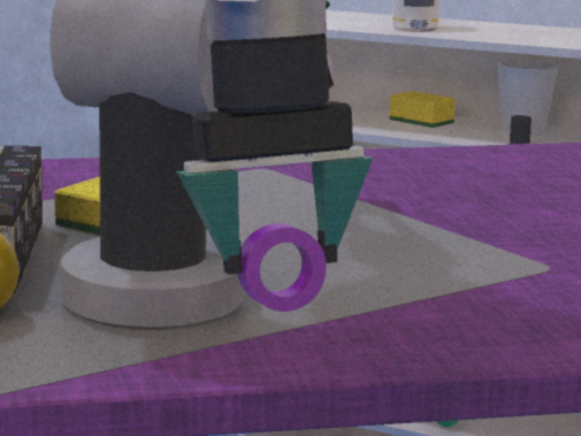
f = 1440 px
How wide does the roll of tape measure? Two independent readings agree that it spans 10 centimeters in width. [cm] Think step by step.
True span ≈ 10.0 cm (given)
No estimate is needed, so the answer is 10.0 cm.
